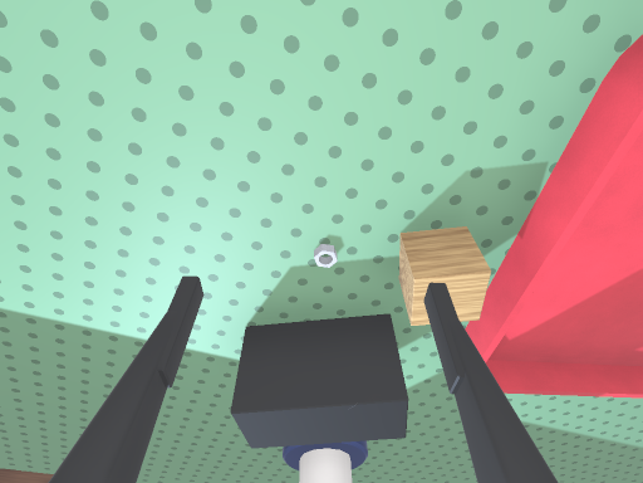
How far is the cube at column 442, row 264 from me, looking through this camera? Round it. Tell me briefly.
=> 19 centimetres.
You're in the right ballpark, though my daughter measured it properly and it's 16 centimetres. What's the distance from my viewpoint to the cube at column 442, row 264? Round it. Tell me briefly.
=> 16 centimetres.
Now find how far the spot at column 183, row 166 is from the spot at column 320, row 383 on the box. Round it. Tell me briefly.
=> 13 centimetres
